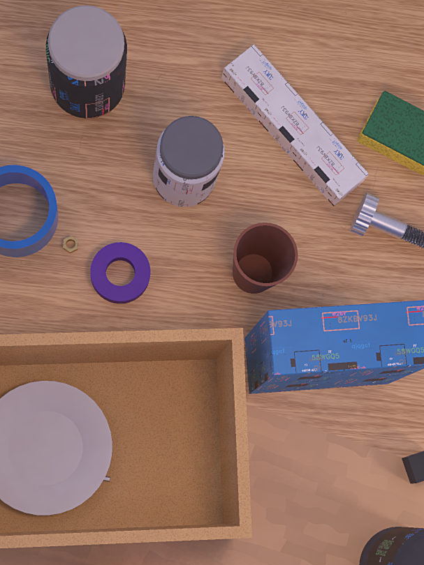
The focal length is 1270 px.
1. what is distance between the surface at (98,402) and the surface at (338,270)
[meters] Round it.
I'd say 0.3 m.
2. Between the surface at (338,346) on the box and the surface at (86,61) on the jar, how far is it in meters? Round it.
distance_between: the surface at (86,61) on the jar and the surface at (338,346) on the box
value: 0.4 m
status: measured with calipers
Using the given value, 0.4 m.
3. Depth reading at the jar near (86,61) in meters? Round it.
Depth: 1.3 m.
